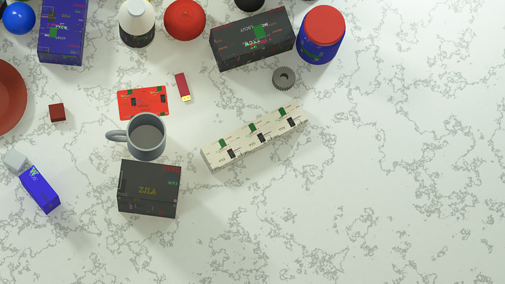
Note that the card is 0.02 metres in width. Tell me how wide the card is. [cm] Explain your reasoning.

Actual span = 2.0 cm, as given
So the width is 2.0 cm.
